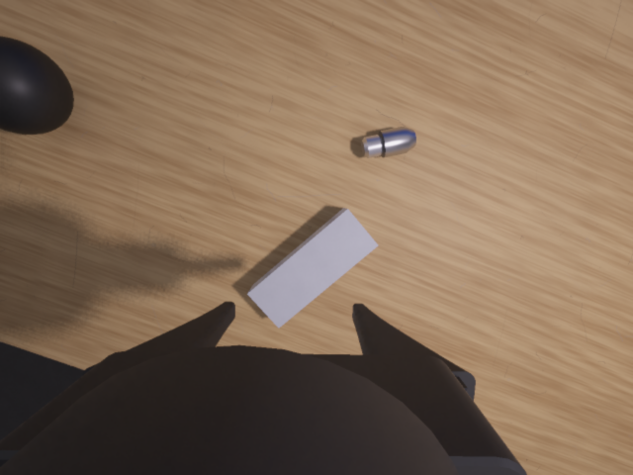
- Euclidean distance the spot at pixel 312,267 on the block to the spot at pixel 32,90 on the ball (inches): 8
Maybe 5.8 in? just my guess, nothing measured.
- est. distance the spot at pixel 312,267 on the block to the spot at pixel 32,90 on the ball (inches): 8
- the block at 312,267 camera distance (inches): 8.7
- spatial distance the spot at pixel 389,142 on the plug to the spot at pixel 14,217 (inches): 11.4
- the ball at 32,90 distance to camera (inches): 7.2
